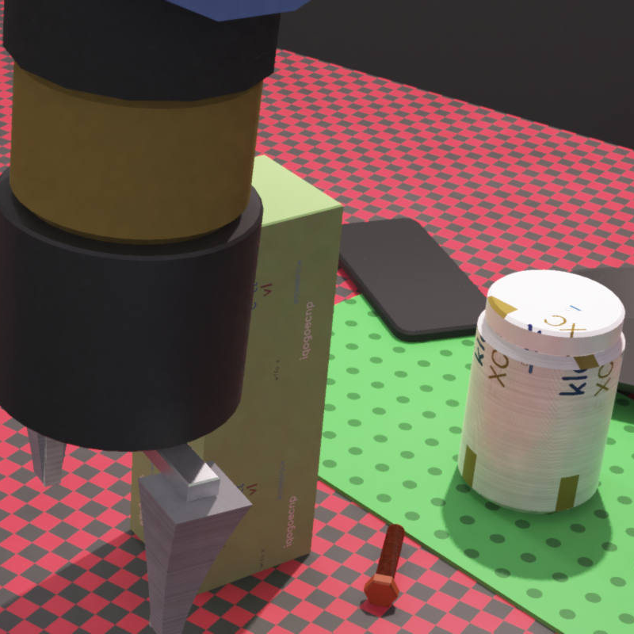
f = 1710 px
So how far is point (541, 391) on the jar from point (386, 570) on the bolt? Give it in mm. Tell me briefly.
Around 127 mm, point to point.
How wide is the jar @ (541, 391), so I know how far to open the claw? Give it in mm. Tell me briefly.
That'd be about 78 mm.
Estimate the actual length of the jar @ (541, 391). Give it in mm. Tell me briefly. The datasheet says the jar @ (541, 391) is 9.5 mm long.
I think there's been a mix-up: it looks like 134 mm, not 9.5 mm.
